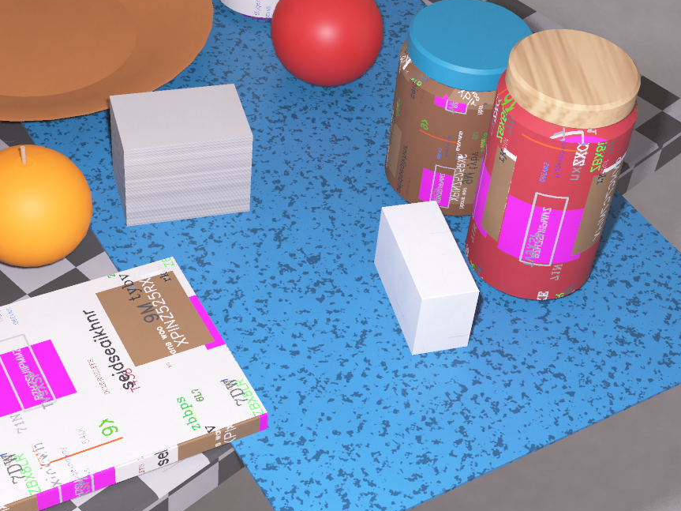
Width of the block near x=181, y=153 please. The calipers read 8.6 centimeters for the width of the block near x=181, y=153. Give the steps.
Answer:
Physical size ≈ 8.6 cm (given)
So the width is 8.6 cm.
